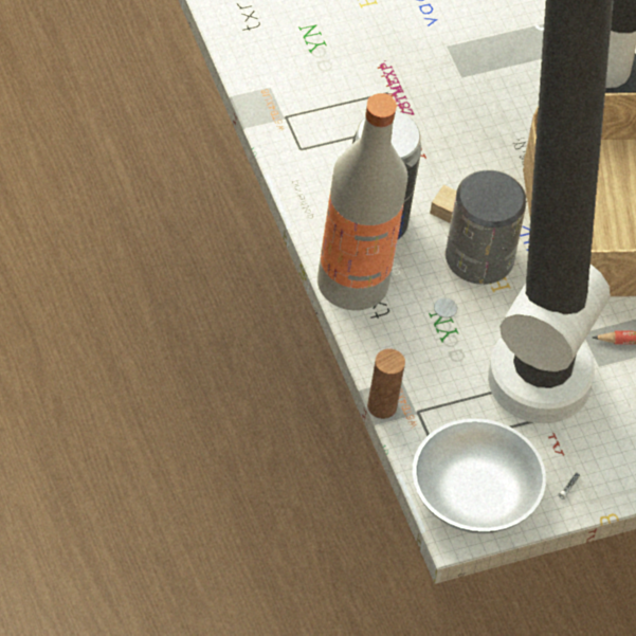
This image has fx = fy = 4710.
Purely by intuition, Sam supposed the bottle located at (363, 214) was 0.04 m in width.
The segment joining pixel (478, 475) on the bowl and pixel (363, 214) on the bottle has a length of 0.29 m.
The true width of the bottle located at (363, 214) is 0.08 m.
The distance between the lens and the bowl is 4.8 m.
